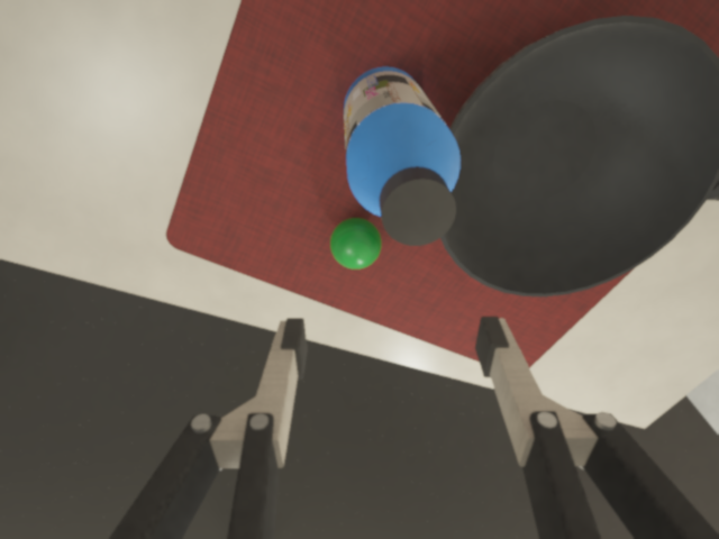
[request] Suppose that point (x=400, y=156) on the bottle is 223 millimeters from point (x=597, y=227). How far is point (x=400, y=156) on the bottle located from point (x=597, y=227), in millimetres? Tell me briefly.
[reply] That's given as 223 millimeters.
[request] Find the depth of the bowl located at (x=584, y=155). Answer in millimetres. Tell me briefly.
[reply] It's 318 millimeters away.
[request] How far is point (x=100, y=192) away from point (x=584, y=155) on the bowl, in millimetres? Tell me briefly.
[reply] Straight line: 356 millimeters.
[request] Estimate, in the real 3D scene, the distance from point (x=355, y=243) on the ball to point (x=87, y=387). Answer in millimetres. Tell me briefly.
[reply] I get 1632 millimeters.
